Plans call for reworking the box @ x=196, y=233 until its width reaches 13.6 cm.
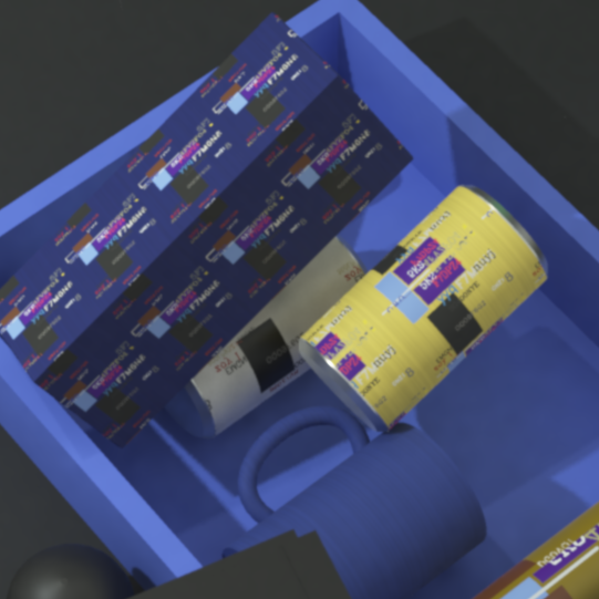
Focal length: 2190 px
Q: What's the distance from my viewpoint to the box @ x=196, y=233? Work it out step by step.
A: Physical span ≈ 10.0 cm
Endpoints: (122, 165), (264, 306)
Span in the image = √((264 - 122)² + (306 - 165)²) = 200 px
Depth = focal length · physical span / span in the image = 2190 · 10.0 / 200 = 109.5 cm
